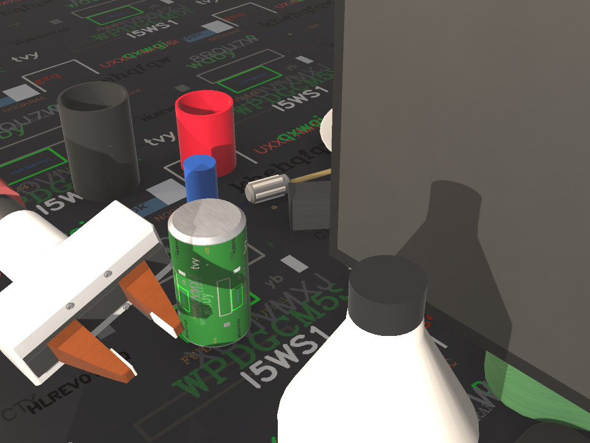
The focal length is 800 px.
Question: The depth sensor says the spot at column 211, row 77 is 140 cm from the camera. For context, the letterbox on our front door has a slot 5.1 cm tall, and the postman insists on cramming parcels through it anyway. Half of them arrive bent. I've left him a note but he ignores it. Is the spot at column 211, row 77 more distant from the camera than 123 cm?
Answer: yes

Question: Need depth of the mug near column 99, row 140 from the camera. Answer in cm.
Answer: roughly 103 cm

